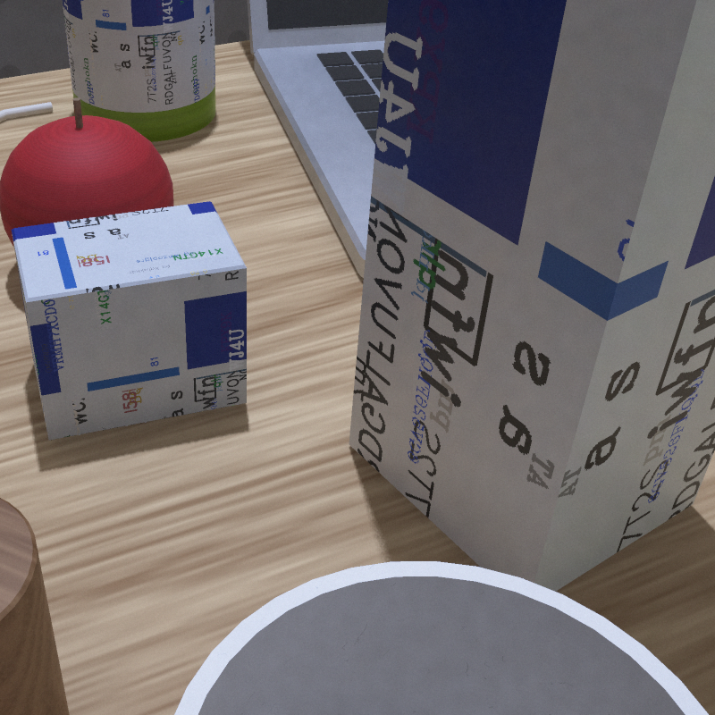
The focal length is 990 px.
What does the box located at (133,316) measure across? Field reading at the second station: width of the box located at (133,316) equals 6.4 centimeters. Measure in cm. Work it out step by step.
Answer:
Actual span = 6.4 cm (from the question)
Answer: 6.4 cm
